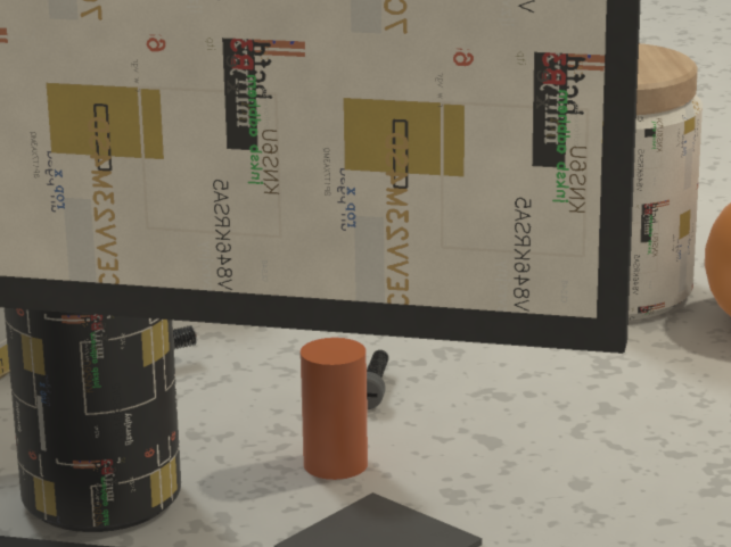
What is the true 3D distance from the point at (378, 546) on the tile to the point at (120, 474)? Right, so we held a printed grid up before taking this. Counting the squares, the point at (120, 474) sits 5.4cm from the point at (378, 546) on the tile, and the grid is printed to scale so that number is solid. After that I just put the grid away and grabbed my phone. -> 5.4cm
